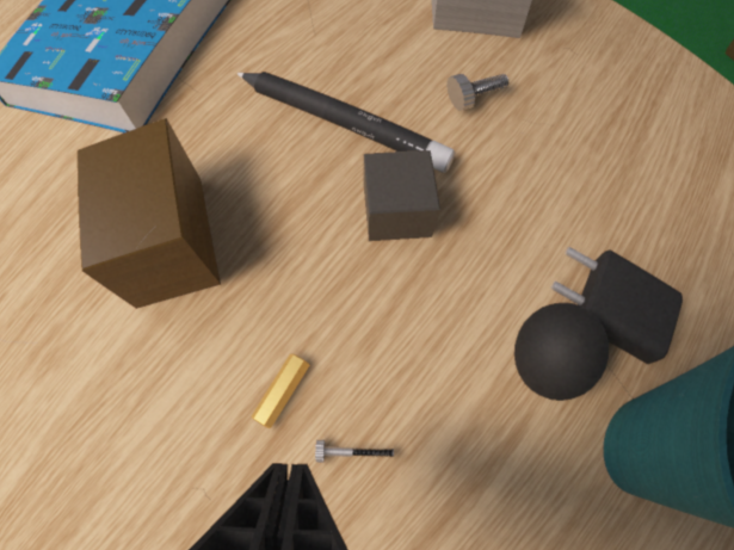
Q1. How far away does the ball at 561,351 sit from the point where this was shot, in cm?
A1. 17.5

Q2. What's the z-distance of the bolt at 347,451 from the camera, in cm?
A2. 19.2

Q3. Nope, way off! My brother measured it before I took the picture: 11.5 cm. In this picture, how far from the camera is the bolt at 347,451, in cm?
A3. 11.5

